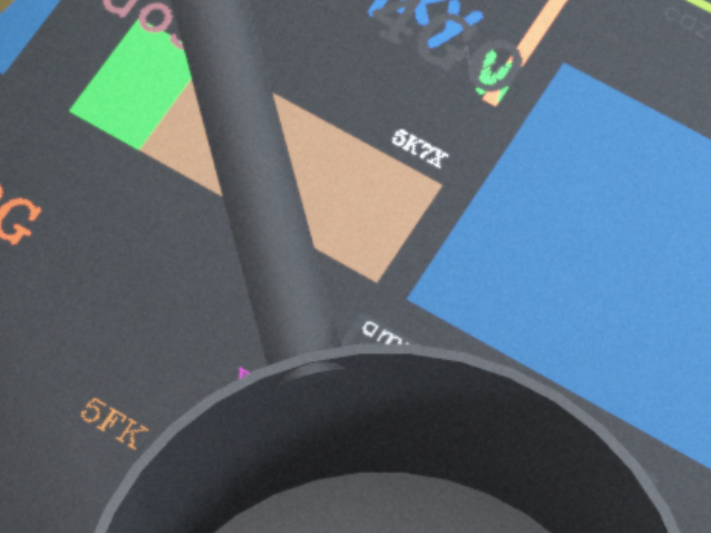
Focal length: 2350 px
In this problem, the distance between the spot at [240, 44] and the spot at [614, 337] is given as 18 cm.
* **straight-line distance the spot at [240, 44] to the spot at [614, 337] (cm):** 18
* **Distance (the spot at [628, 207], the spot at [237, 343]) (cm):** 14.8
